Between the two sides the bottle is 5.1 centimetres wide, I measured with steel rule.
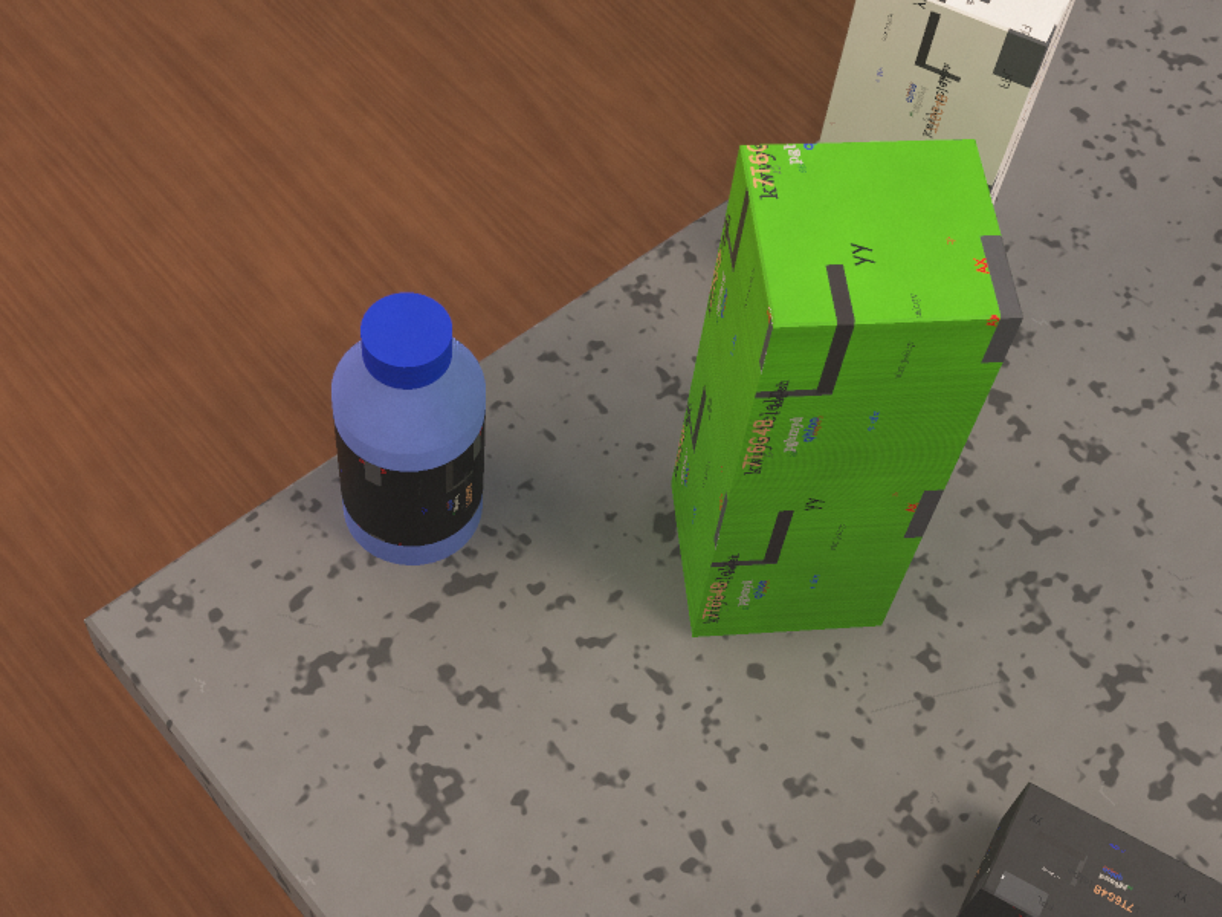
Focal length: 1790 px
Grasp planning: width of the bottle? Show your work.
Real span = 5.1 cm (as stated)
Answer: 5.1 cm
